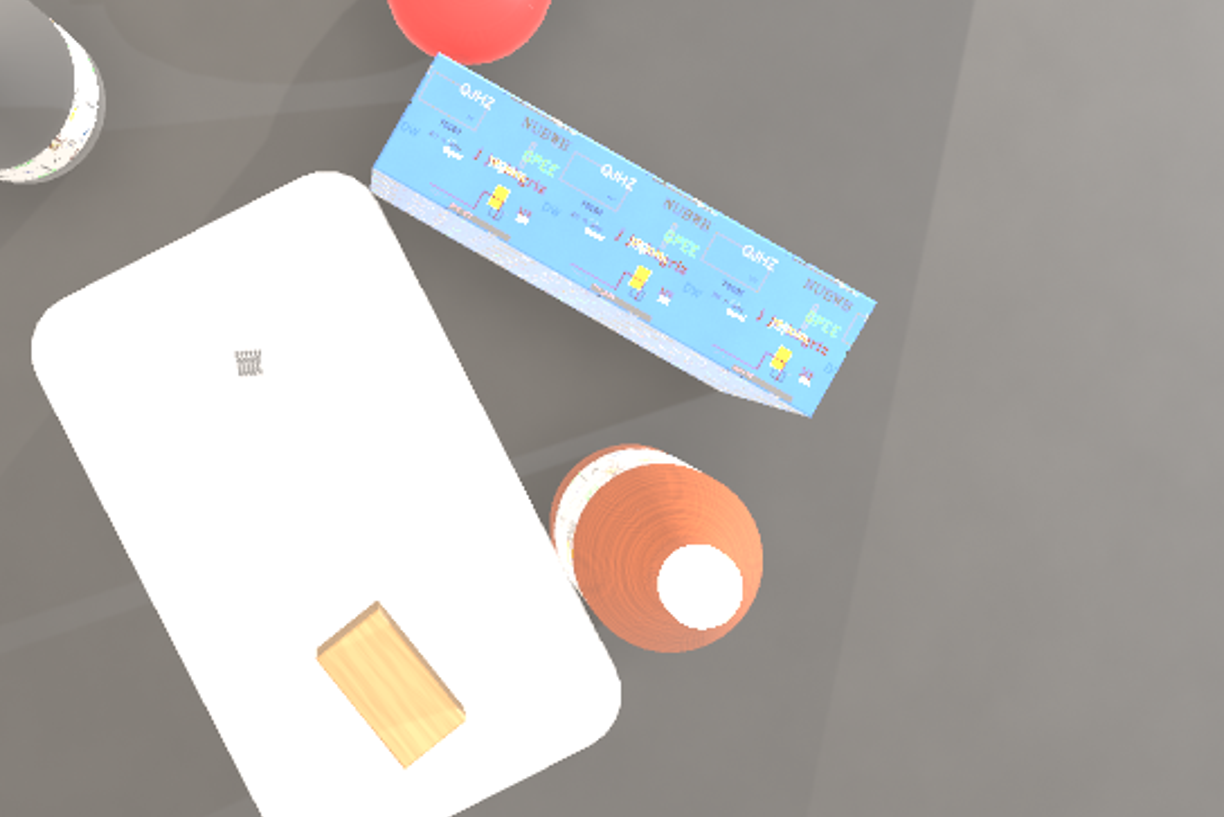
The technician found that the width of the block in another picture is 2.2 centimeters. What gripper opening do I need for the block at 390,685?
around 3.4 centimeters
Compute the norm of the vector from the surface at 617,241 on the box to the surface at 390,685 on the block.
around 21.4 centimeters
